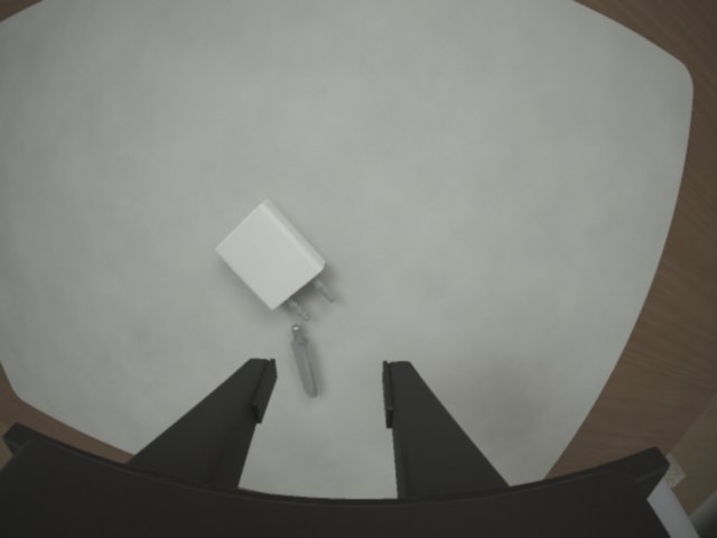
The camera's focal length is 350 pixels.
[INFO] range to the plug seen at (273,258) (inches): 6.7
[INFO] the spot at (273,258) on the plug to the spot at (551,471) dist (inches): 12.3
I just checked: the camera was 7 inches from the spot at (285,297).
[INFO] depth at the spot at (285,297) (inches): 7
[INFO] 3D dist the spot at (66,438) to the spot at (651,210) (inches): 24.1
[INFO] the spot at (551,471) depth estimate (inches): 10.1
